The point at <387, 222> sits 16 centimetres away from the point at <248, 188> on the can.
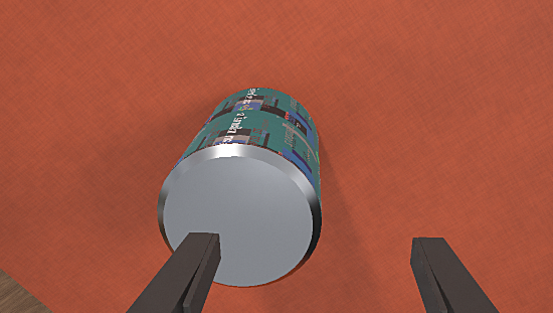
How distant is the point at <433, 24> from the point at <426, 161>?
8.9 centimetres
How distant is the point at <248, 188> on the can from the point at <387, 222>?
16 centimetres
